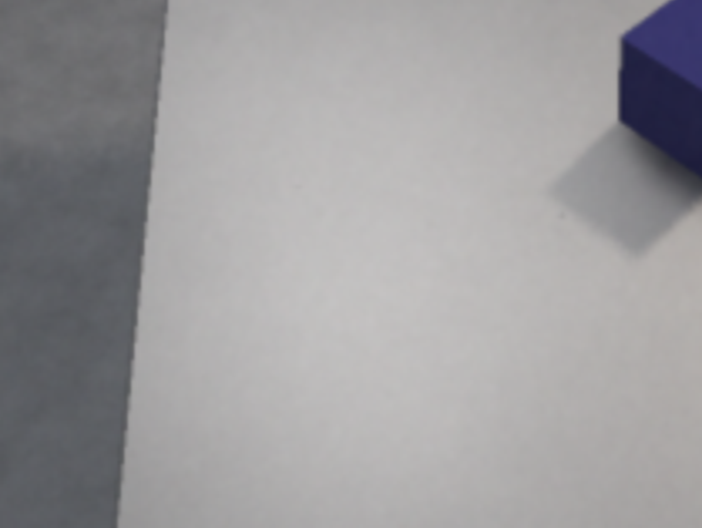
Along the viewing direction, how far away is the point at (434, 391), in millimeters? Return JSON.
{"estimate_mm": 317}
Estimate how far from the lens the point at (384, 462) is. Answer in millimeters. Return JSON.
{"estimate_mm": 307}
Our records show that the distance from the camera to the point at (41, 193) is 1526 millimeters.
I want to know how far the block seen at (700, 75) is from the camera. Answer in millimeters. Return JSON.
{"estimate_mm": 321}
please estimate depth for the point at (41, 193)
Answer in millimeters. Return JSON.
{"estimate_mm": 1526}
